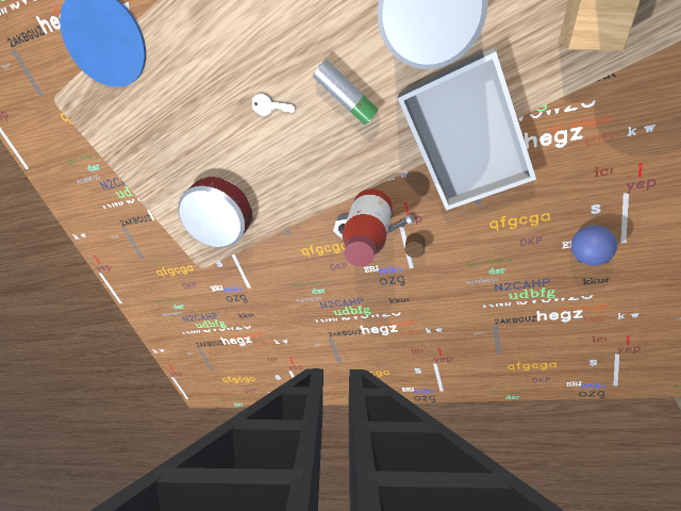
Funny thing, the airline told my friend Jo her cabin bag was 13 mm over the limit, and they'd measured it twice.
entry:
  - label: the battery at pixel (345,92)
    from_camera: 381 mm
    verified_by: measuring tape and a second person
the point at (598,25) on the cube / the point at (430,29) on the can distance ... 130 mm.
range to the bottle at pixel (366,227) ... 394 mm.
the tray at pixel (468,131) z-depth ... 395 mm.
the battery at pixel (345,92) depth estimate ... 381 mm.
